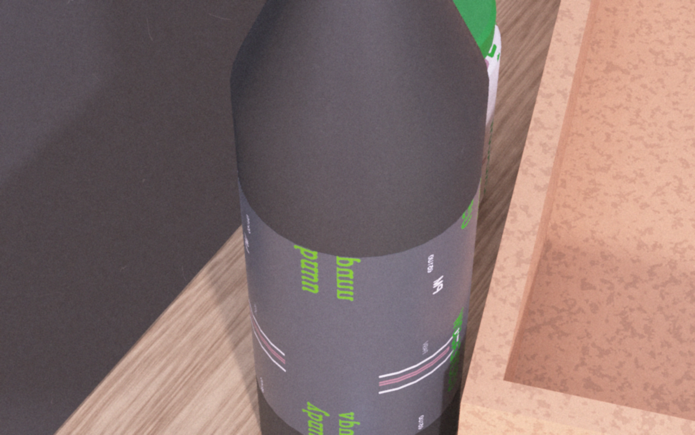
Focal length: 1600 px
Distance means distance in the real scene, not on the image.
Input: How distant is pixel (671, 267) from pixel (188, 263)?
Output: 50.9 cm.
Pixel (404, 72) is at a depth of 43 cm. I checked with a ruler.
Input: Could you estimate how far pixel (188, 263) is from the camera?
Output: 109.3 cm.
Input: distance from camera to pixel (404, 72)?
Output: 43 cm.
